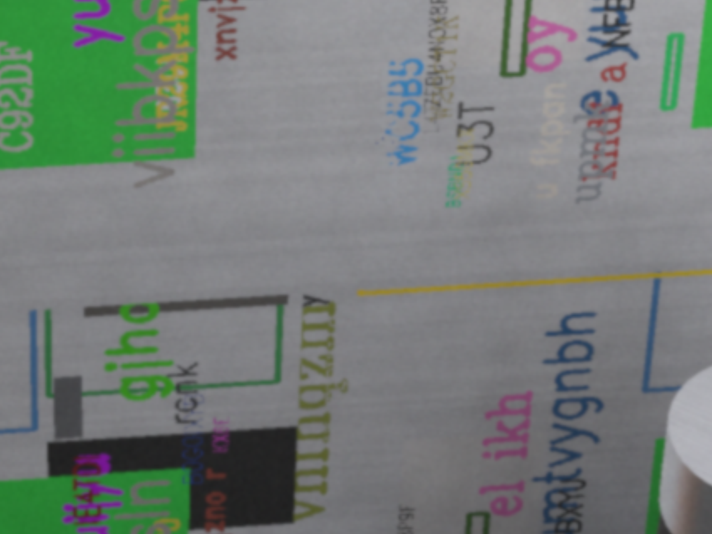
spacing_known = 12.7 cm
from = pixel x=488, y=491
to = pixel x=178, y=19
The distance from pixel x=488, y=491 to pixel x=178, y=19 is 12.7 cm.
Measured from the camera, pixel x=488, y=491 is 88 cm away.
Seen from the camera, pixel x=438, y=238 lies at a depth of 83.4 cm.
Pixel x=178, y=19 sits 79.3 cm from the camera.
